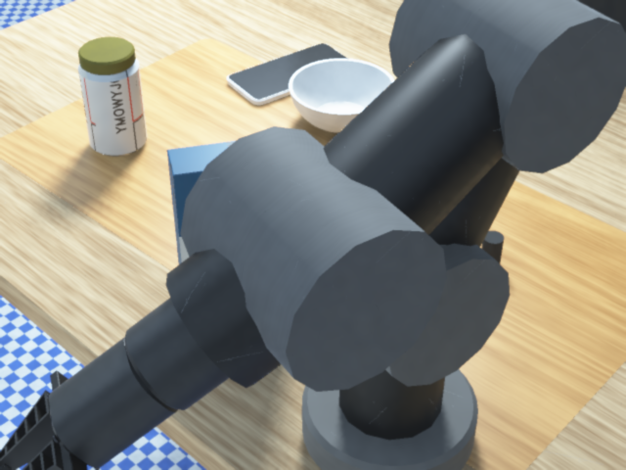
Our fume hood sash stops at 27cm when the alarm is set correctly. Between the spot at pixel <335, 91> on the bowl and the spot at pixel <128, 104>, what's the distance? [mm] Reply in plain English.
I get 247 millimetres.

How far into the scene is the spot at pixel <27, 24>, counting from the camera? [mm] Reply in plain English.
I'd say 1327 millimetres.

